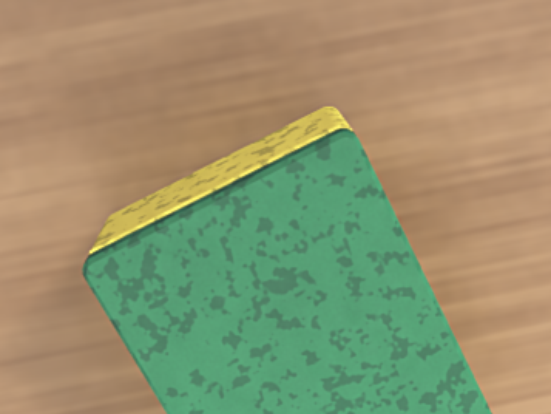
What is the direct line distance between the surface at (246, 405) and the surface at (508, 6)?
10.7 centimetres

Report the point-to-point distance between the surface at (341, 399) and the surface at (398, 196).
5.3 centimetres

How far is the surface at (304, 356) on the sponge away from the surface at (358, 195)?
3.6 centimetres

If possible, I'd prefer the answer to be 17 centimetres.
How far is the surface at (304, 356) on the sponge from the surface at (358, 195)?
3.6 centimetres

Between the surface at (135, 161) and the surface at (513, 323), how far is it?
10.2 centimetres

